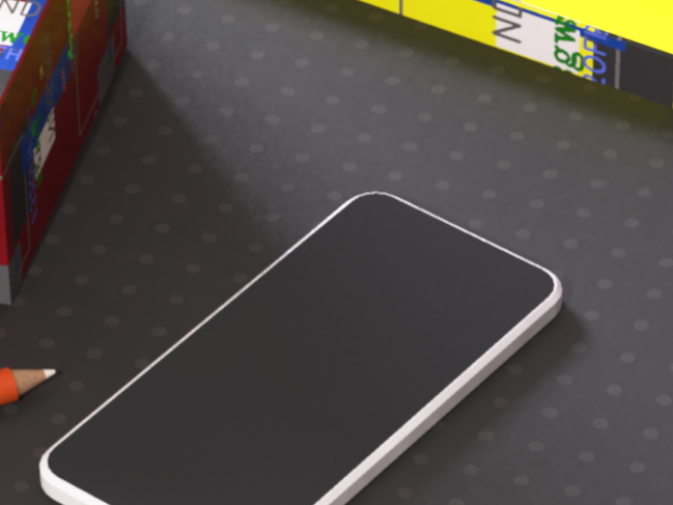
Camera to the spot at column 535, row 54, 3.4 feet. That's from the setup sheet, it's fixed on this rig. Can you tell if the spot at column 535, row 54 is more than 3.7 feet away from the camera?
no
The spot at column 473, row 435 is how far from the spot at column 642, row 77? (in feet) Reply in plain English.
0.4 feet
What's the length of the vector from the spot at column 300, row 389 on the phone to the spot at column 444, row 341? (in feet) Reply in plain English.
0.1 feet
